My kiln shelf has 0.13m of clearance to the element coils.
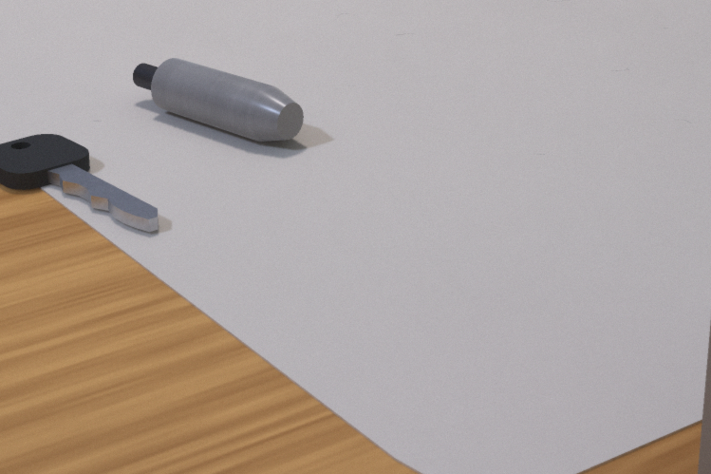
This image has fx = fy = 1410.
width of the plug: 0.01m
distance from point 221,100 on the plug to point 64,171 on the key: 0.04m
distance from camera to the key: 0.27m
